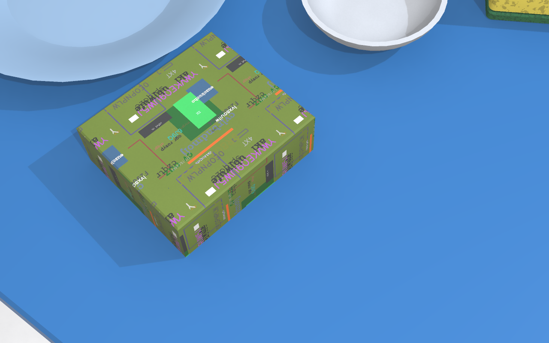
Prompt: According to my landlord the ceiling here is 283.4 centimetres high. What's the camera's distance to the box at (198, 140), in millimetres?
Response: 330 millimetres

